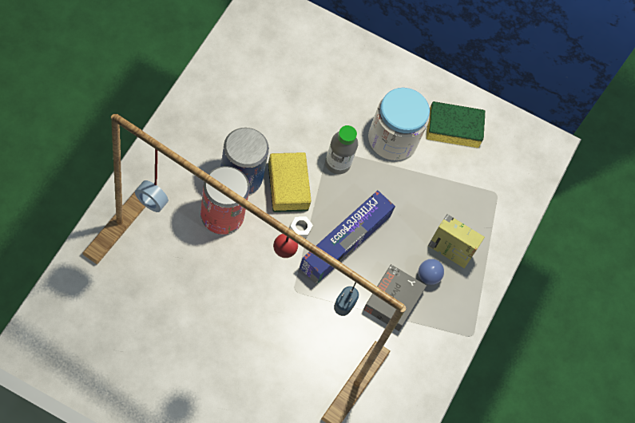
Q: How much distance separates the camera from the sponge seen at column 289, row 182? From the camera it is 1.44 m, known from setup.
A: 1.44 m
